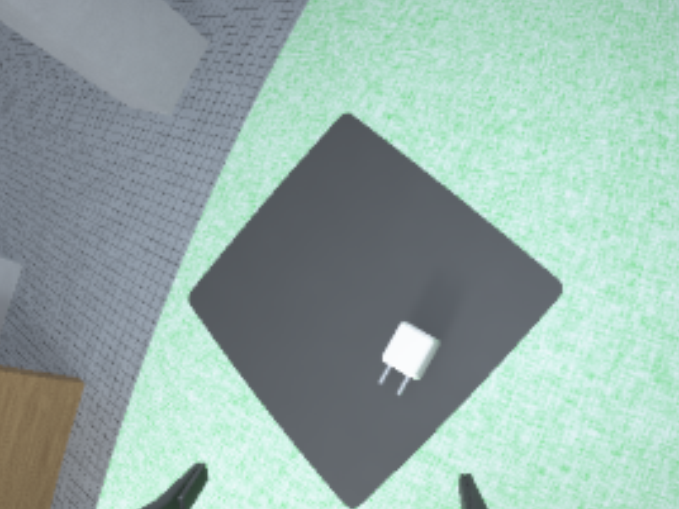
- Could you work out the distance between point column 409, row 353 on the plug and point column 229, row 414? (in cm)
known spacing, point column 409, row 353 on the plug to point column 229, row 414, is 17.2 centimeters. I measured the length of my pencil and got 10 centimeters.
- I'll go with the given 17.2 centimeters.
